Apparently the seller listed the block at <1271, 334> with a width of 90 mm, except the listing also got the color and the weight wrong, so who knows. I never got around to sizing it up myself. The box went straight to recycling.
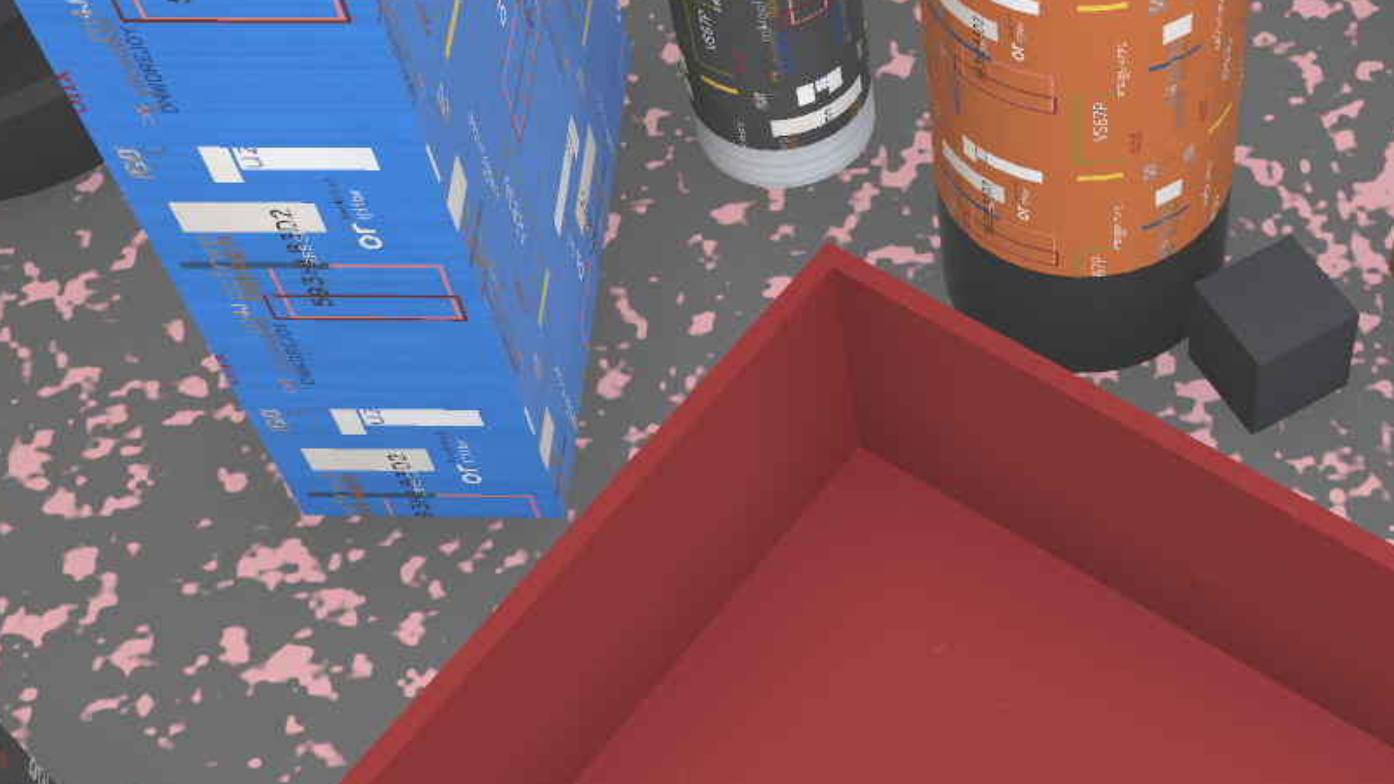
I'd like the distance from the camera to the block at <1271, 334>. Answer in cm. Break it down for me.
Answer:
True span ≈ 4.1 cm
Opposite edges: (1201, 370), (1343, 296)
Span in pixels = √((1343 - 1201)² + (370 - 296)²) = 160 px
Focal length ≈ 2240 px
Depth = focal length × true span / span in pixels = 2240 × 4.1 / 160 = 57.4 cm
